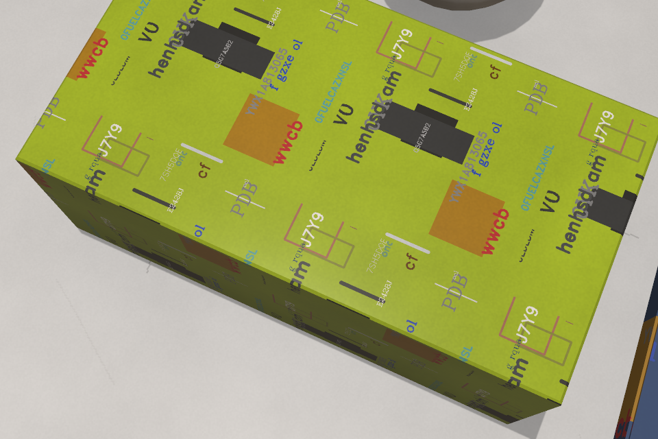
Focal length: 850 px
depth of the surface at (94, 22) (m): 0.32
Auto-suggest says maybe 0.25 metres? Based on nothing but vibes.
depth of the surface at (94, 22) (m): 0.32
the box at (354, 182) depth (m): 0.232
